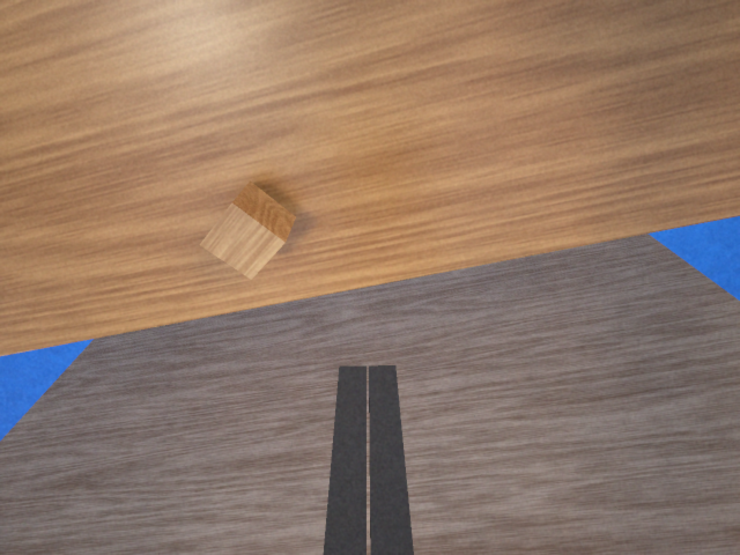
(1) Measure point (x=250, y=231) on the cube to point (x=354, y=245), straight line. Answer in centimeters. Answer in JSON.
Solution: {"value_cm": 4.9}
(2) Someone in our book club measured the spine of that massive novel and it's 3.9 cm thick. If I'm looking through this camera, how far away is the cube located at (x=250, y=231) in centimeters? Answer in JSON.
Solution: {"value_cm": 14.3}
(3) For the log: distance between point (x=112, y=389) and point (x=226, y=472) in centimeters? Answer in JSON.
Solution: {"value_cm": 31.6}
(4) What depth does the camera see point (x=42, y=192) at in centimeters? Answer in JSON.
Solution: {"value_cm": 16}
